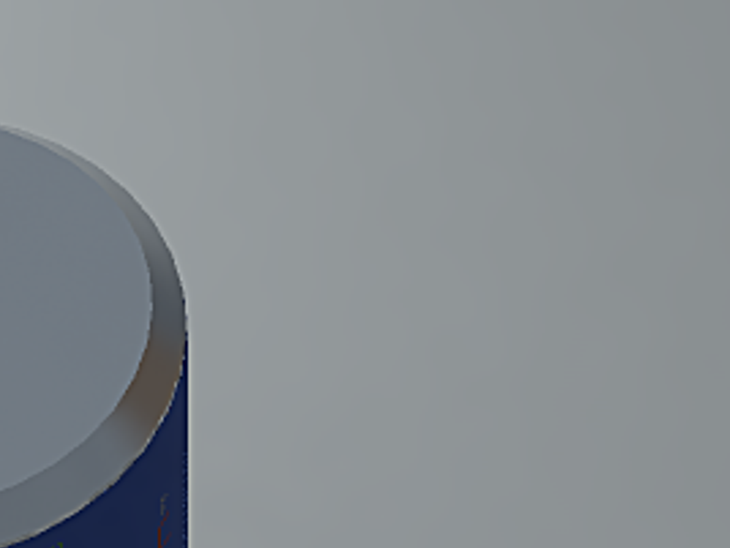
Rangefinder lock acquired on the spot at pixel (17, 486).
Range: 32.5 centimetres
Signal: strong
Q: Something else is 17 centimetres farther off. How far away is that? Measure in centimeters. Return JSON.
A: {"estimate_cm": 49.5}
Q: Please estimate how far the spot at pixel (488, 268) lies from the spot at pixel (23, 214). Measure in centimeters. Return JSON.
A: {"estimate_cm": 19.1}
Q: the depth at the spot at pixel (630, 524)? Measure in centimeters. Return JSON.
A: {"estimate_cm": 49.2}
